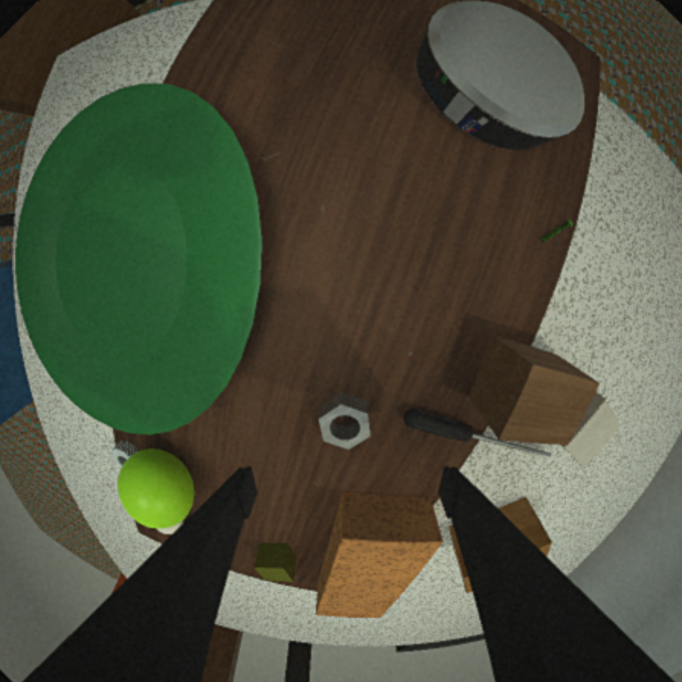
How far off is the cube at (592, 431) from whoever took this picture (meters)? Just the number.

0.123

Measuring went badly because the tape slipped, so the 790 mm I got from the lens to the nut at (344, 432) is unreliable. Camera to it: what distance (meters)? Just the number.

0.159

